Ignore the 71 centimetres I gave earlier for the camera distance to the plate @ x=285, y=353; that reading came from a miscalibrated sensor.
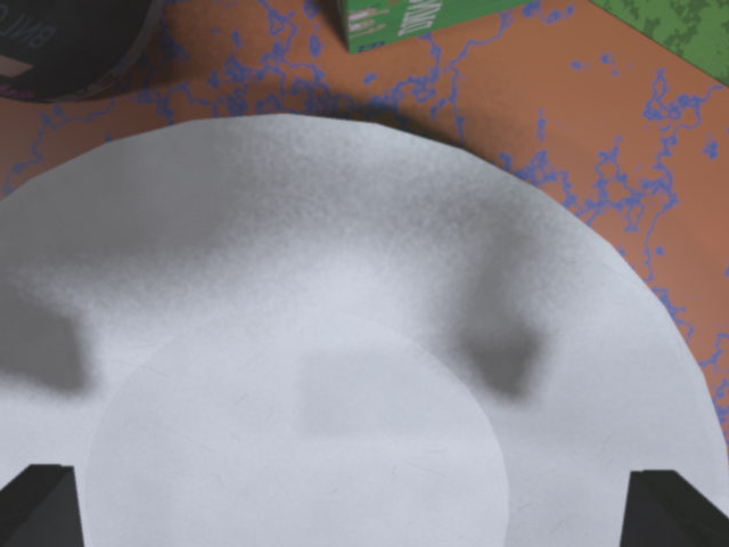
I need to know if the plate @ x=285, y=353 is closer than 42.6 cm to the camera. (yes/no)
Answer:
Yes.
